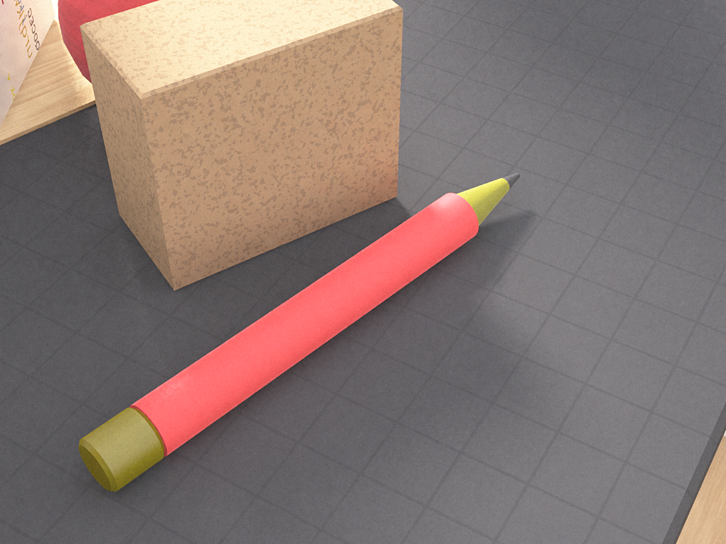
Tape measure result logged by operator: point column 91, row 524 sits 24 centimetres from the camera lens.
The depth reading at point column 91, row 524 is 24 centimetres.
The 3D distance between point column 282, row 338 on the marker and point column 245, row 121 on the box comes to 5.5 centimetres.
